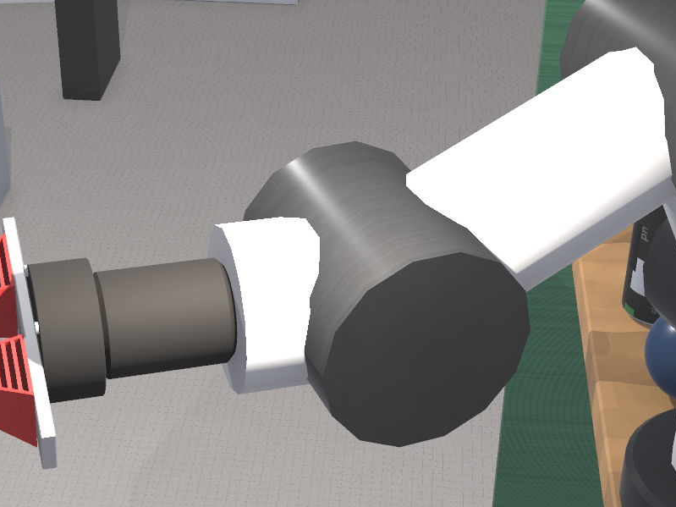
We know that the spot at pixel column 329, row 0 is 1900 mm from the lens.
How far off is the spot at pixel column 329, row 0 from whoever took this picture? That's 1900 mm.
